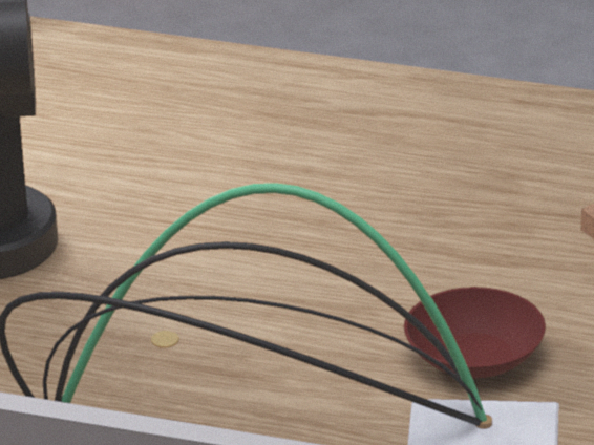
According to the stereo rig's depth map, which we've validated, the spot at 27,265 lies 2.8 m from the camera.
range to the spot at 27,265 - 2.8 m
